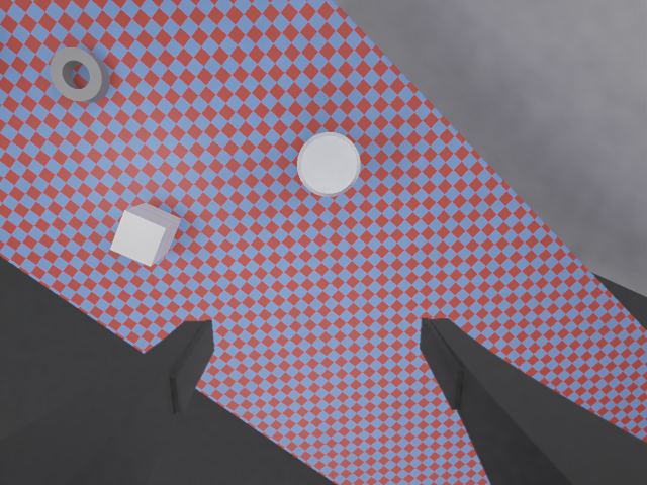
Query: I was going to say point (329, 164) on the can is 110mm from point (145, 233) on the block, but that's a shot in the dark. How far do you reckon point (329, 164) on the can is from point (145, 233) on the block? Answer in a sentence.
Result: The segment joining point (329, 164) on the can and point (145, 233) on the block has a length of 247mm.
